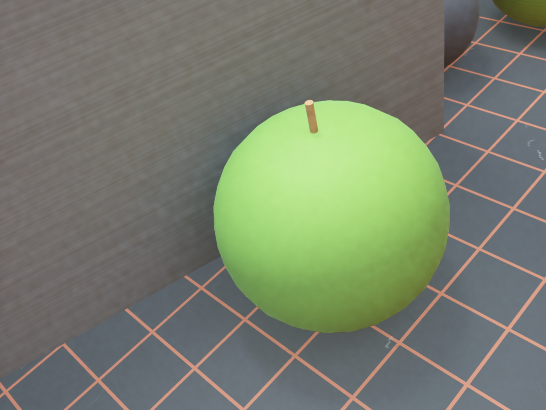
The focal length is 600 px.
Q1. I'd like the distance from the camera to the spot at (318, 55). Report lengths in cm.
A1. 21.8 centimetres

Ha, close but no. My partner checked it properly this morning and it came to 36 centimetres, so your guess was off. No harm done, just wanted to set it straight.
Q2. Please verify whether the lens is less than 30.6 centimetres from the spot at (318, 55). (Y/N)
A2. N

